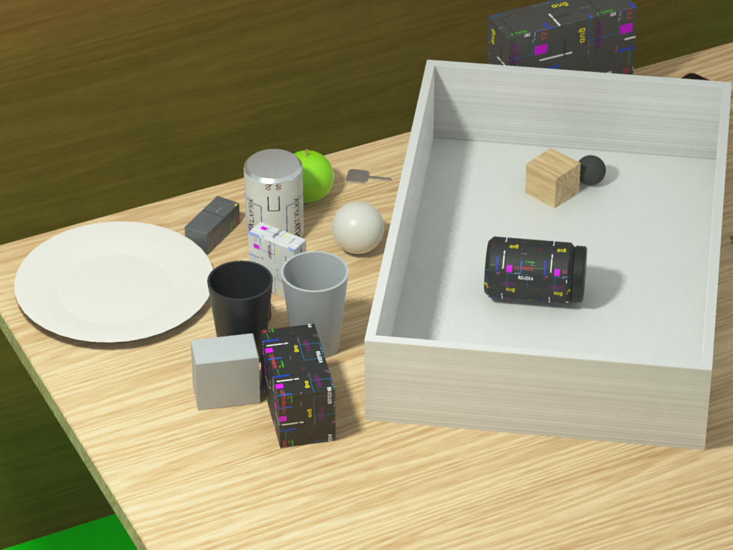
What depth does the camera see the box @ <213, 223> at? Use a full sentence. The scene depth at the box @ <213, 223> is 12 feet.
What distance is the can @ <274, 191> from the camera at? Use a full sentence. The can @ <274, 191> sits 11.9 feet from the camera.
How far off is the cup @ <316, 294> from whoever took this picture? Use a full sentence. The range from the camera to the cup @ <316, 294> is 11.2 feet.
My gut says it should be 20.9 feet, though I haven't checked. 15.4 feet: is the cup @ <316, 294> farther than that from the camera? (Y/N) N.
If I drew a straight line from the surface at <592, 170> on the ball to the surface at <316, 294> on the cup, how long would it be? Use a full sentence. The 3D distance between the surface at <592, 170> on the ball and the surface at <316, 294> on the cup comes to 1.7 feet.
